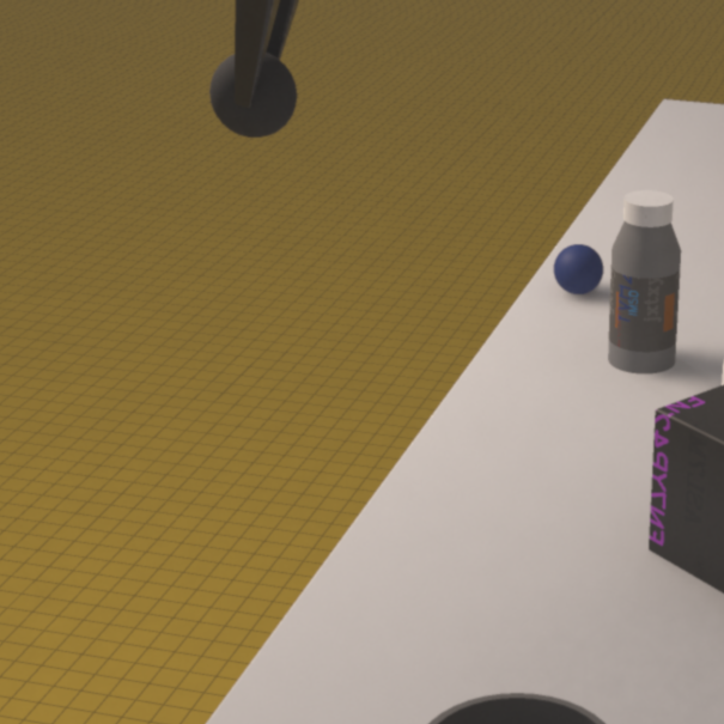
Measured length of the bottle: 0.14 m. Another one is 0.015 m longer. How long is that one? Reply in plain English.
That would be 0.155 m.

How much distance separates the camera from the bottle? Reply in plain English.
Measured from the camera, the bottle is 1.323 m away.

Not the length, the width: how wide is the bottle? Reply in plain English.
For the bottle, the width is 0.052 m.

